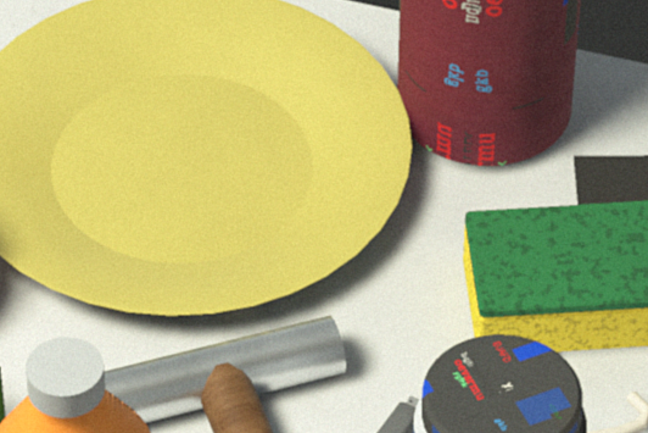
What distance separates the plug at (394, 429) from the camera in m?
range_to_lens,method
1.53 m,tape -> It's 1.53 m, as stated.
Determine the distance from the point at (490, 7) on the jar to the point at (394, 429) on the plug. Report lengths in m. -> 0.2 m
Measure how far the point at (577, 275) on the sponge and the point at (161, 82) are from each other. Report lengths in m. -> It comes to 0.25 m.
